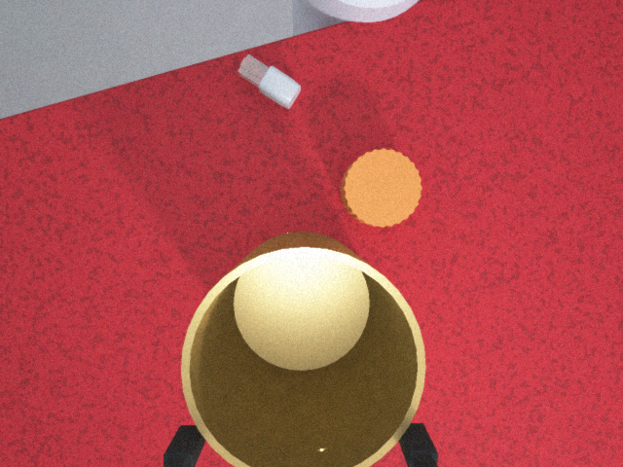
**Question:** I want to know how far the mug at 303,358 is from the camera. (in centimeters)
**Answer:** Approximately 24.5cm.

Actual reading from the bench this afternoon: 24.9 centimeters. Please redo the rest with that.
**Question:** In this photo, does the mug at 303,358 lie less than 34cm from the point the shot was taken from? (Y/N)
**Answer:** Y

